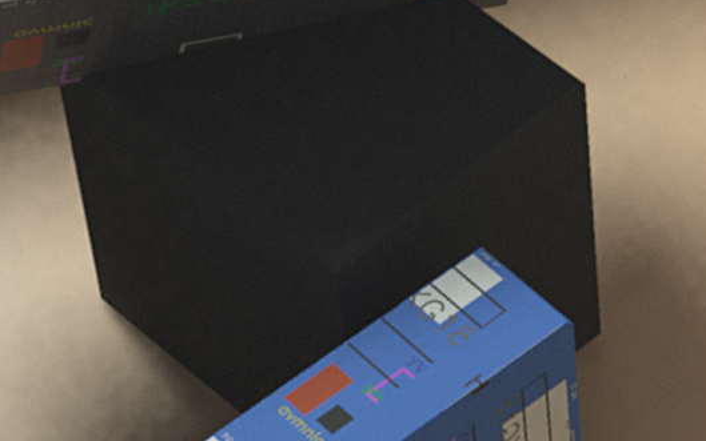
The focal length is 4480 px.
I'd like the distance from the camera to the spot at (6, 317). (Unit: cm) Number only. 96.8
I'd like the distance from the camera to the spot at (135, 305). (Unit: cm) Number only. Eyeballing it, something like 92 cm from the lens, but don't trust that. 95.5
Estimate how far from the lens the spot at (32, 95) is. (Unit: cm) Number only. 101
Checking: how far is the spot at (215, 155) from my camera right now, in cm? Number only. 88.6
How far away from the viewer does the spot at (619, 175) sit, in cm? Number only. 98
